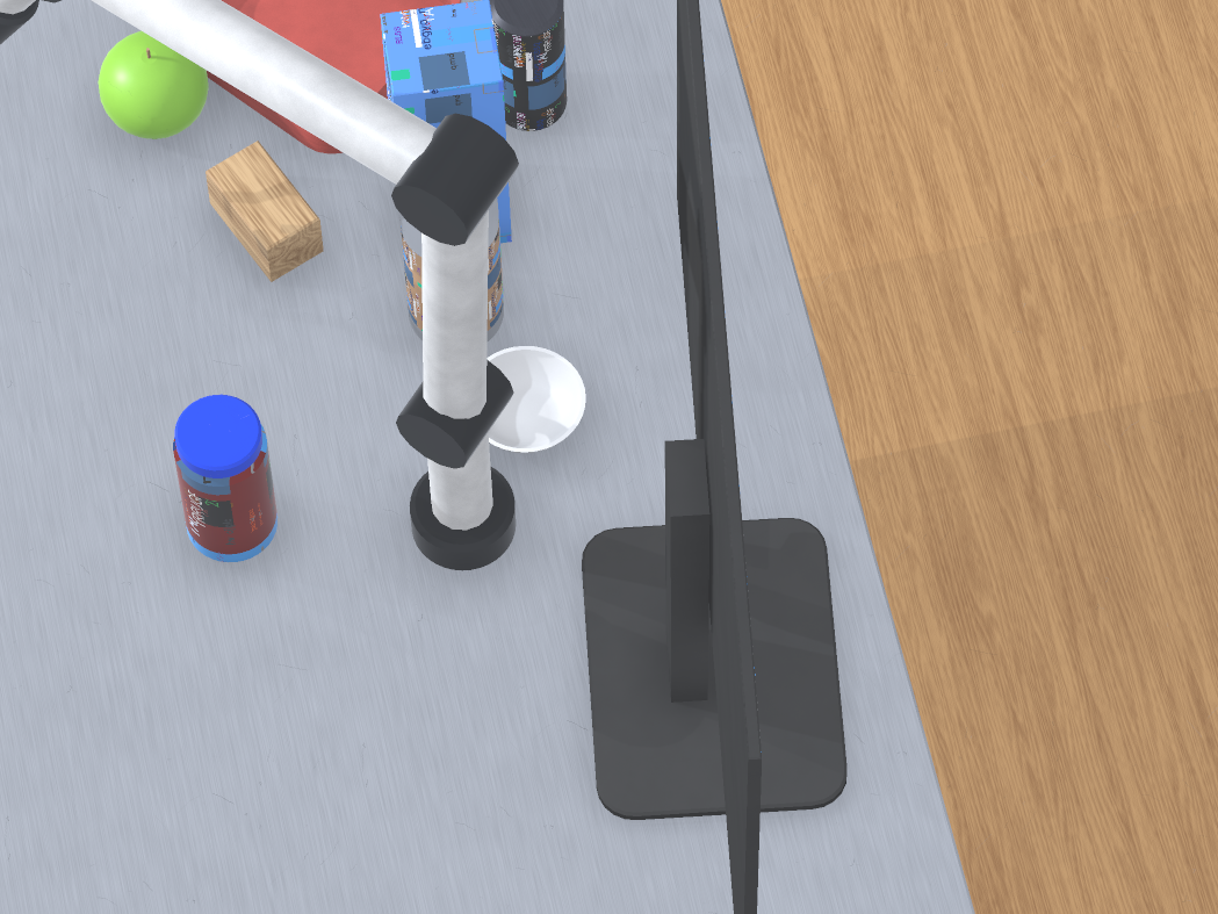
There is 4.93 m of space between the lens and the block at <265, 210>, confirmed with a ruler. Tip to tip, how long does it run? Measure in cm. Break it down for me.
Distance from the camera ~ 493.0 cm (given)
Edge pixels: (225, 160), (304, 262)
Size in the image = sqrt((304 - 225)**2 + (262 - 160)**2) = 129 px
Focal length ~ 5370 px
True size = distance from the camera * size in the image / focal length = 493.0 * 129 / 5370 = 11.8 cm
